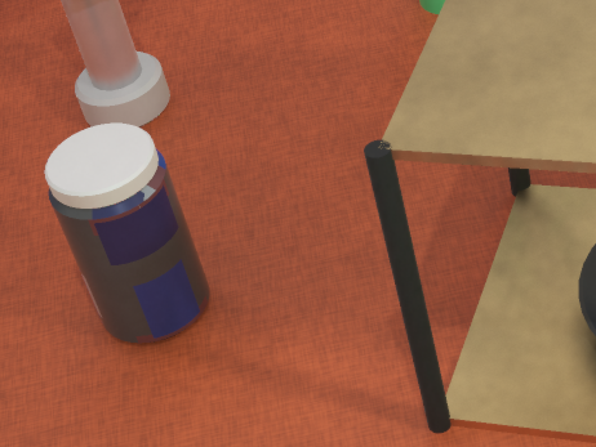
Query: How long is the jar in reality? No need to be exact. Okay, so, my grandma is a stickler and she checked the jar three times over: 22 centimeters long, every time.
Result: 22 centimeters
